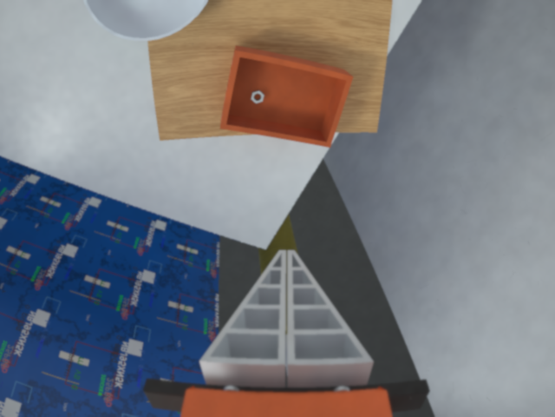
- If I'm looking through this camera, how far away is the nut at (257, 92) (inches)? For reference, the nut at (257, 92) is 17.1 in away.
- 17.1 in
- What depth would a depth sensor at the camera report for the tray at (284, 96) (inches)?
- 17.7 in
